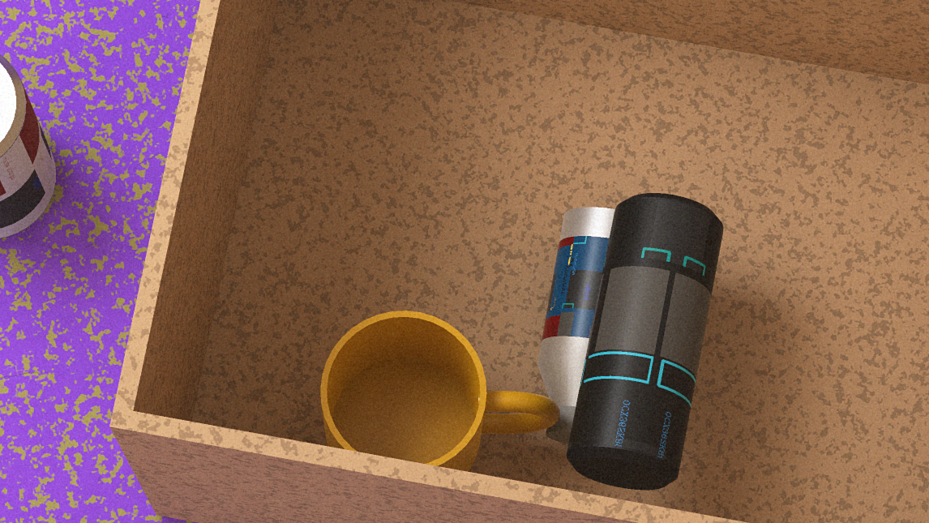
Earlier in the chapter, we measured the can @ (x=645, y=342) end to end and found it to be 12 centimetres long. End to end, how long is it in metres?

0.12 m

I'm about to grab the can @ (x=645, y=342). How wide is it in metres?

0.04 m

